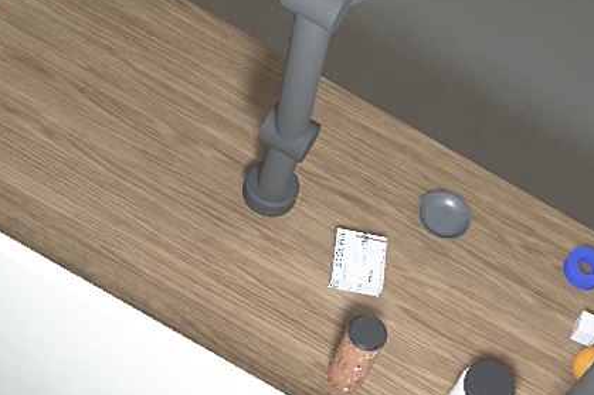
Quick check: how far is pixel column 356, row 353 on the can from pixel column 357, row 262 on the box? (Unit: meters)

0.21 m

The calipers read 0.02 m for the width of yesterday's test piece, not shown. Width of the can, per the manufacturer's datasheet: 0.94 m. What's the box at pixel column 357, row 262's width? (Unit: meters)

0.07 m

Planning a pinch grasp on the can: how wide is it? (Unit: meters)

It looks closer to 0.05 m, so I'd double-check that 0.94 m.

